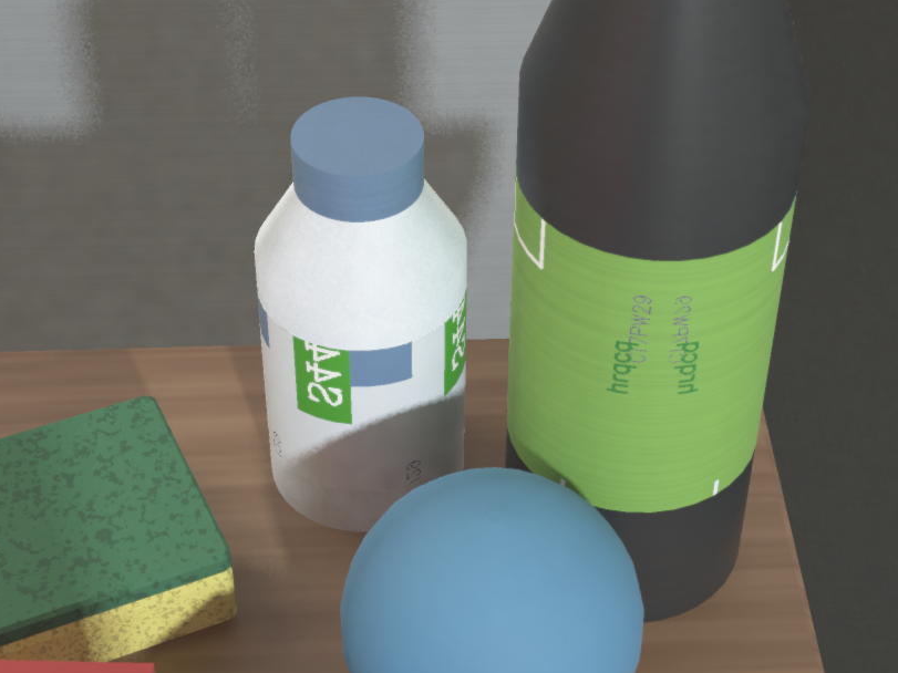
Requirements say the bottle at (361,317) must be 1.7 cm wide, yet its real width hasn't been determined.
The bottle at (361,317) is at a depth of 44.1 cm.
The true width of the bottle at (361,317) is 4.9 cm.
